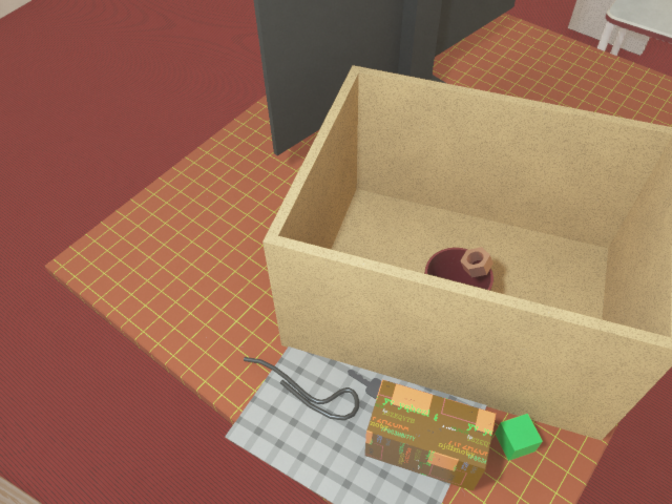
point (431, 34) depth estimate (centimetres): 91
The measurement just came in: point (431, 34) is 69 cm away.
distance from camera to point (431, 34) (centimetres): 69
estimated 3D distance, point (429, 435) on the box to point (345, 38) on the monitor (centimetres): 39
